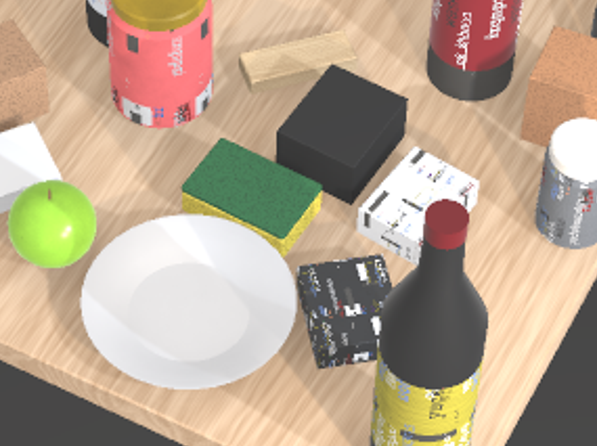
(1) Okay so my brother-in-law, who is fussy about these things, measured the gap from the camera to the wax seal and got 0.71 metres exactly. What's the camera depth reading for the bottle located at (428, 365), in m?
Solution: approximately 1.63 metres
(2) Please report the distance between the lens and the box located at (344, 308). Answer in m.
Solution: approximately 1.85 metres
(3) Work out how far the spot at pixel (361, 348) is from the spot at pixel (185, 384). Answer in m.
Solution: approximately 0.14 metres
